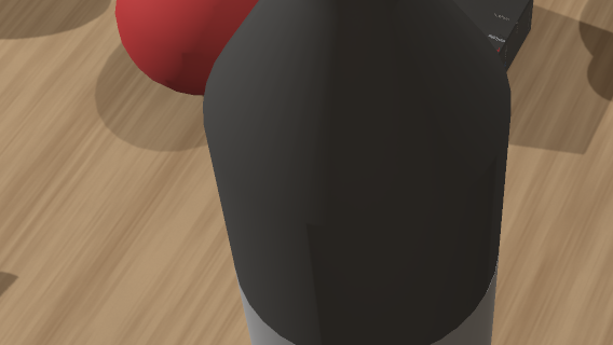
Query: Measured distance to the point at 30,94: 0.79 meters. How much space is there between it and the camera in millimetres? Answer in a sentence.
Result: The depth is 790 millimeters.
